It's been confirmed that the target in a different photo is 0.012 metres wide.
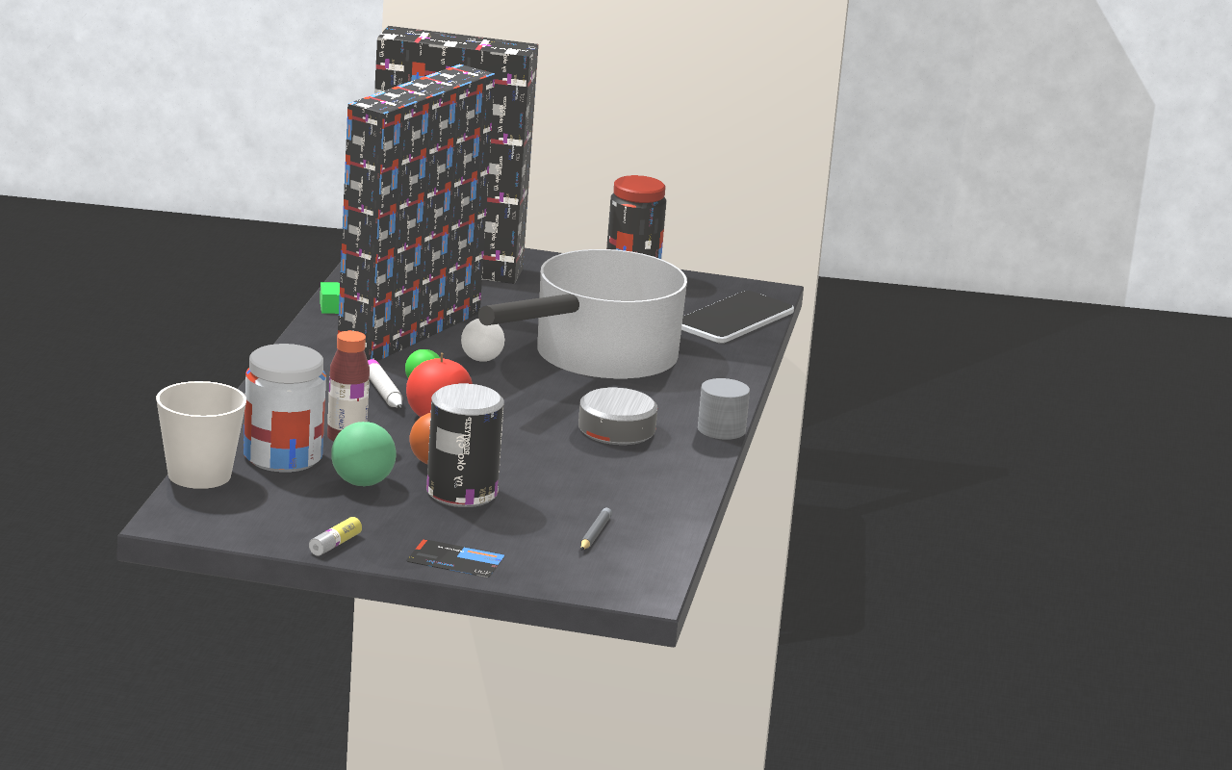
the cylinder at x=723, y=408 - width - 0.05 metres
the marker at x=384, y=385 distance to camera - 3.3 metres
